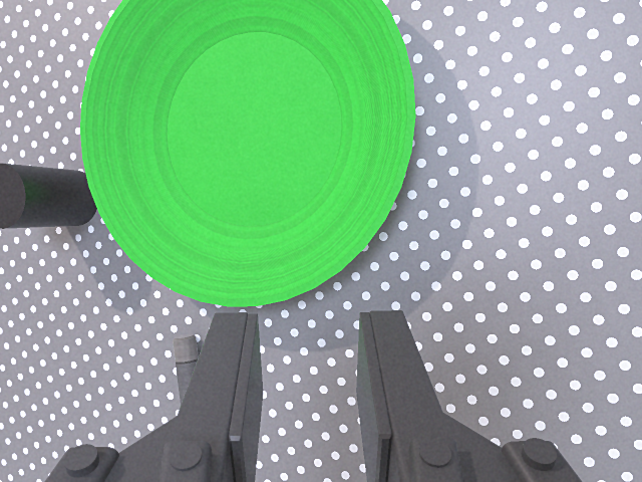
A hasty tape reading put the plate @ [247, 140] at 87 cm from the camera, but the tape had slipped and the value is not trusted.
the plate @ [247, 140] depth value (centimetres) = 24
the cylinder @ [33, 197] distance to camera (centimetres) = 23
